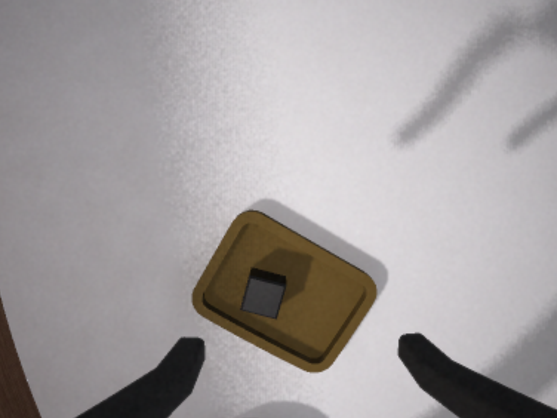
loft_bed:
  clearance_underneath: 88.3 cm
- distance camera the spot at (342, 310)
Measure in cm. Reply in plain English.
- About 27.9 cm.
